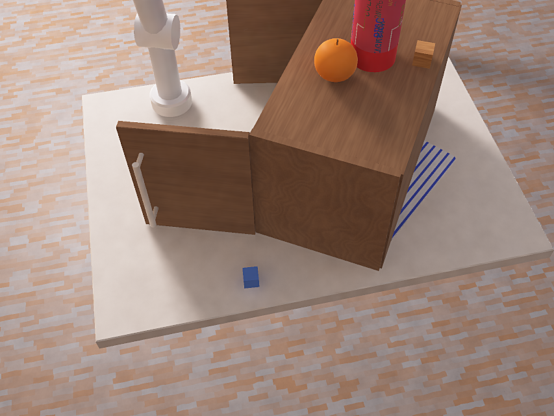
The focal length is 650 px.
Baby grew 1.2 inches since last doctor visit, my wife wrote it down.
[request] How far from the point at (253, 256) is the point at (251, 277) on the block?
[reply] 2.5 inches
